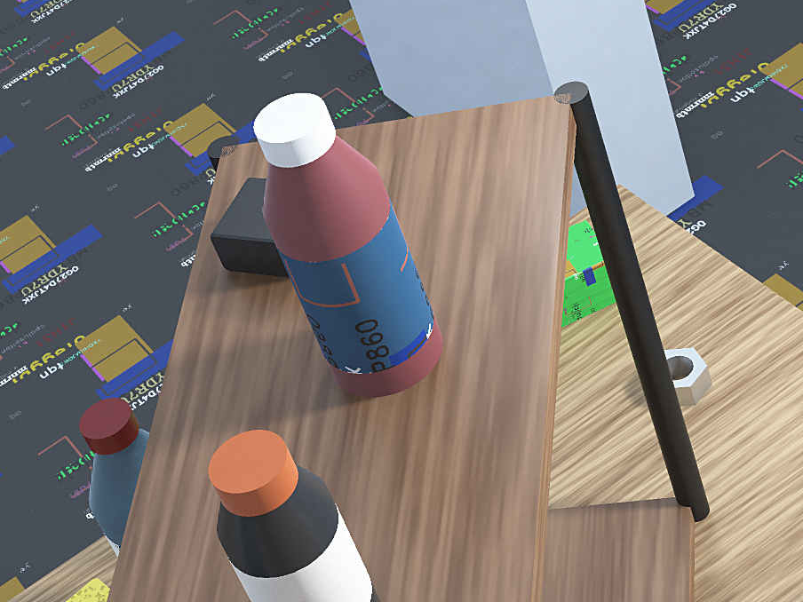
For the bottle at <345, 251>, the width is 4.9 centimetres.
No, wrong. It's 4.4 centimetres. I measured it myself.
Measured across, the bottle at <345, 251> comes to 4.4 centimetres.
